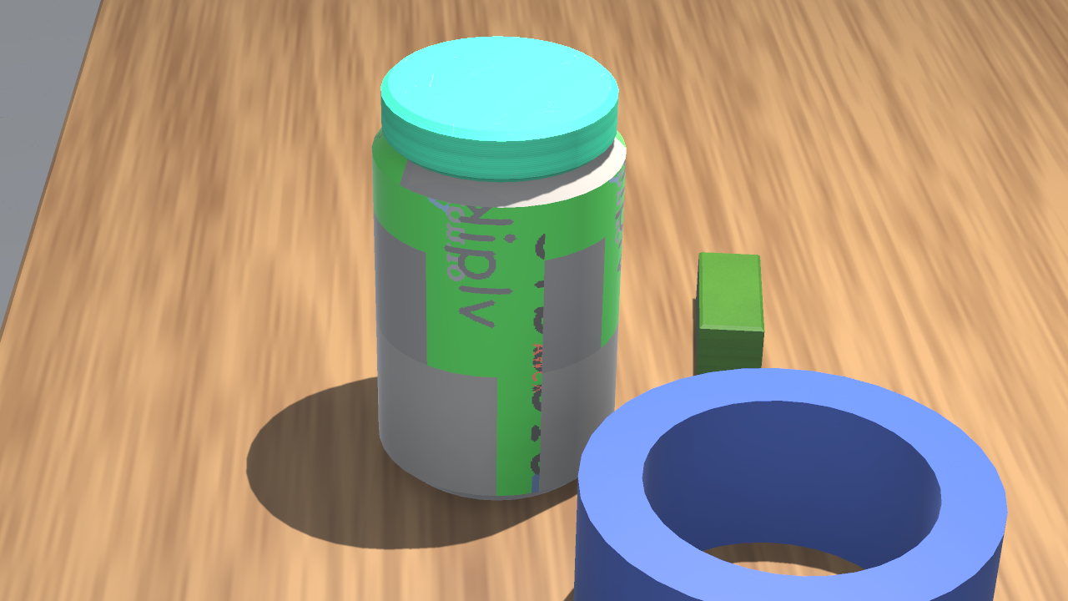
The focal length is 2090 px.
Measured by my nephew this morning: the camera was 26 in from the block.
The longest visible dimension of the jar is 5.2 in.
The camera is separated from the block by 26 in.
